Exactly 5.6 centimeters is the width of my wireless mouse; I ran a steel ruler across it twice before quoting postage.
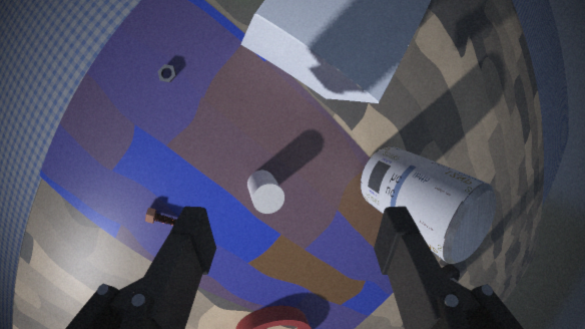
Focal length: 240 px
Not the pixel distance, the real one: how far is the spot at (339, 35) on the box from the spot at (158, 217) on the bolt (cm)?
19.2 cm
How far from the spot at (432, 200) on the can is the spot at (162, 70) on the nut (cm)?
21.9 cm
